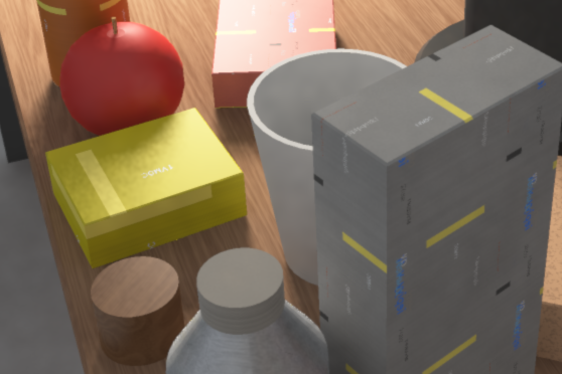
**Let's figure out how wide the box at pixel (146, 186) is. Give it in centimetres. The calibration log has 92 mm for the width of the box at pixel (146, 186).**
9.2

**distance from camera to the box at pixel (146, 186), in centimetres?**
61.3

